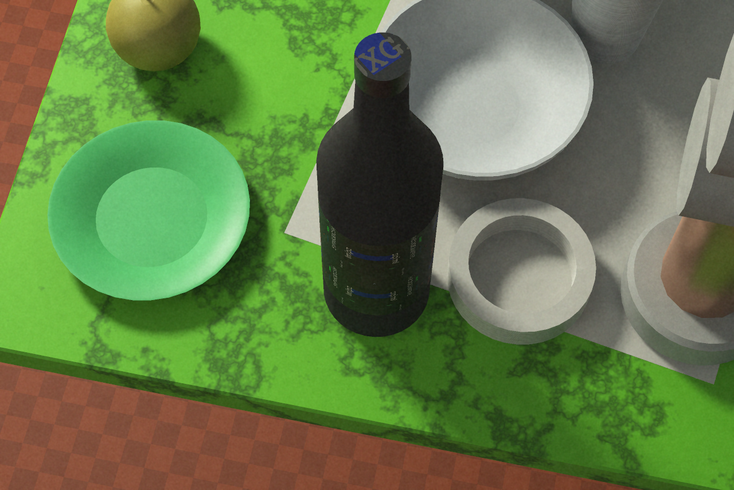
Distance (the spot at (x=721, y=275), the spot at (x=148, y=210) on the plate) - 16.1 inches
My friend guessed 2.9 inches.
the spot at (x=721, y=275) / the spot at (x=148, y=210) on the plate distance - 16.1 inches
